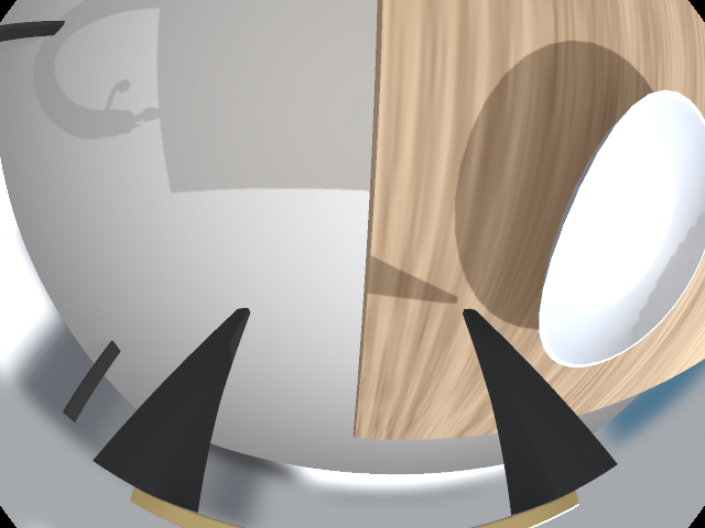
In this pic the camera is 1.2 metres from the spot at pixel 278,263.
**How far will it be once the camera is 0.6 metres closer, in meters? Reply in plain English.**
That would be 0.6 metres.

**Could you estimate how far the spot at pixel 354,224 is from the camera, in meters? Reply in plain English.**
1.067 metres.

